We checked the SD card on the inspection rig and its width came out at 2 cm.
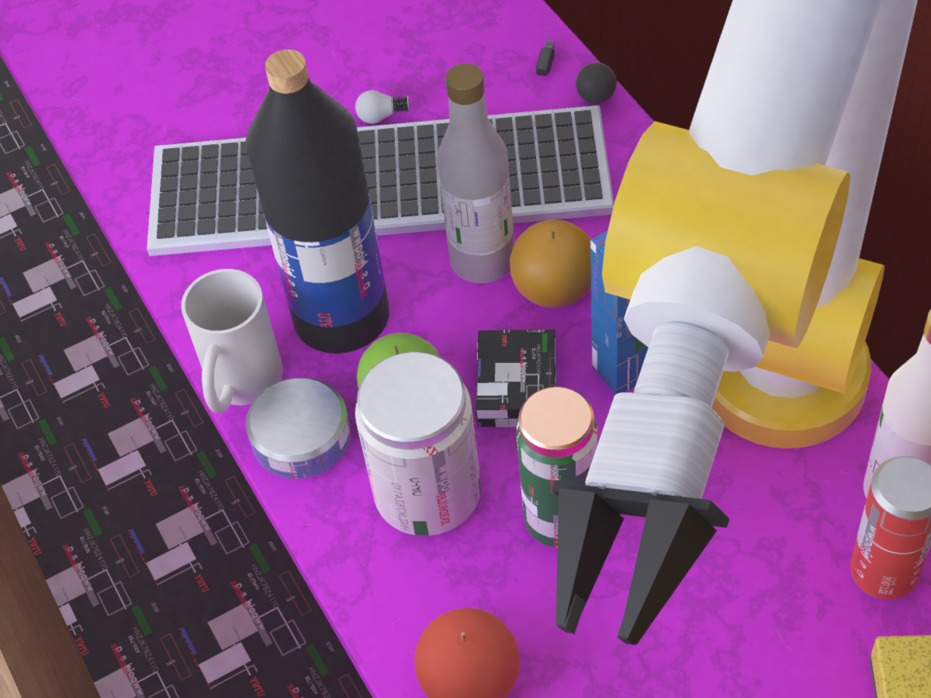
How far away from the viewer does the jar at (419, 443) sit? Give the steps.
True size: about 8.6 cm
Edges: (363, 451), (474, 435)
Apparent size = sqrt((474 - 363)^2 + (451 - 435)^2) = 112 px
Focal length: about 1620 px
Distance from the camera = focal length * true size / apparent size = 1620 * 8.6 / 112 = 124.4 cm
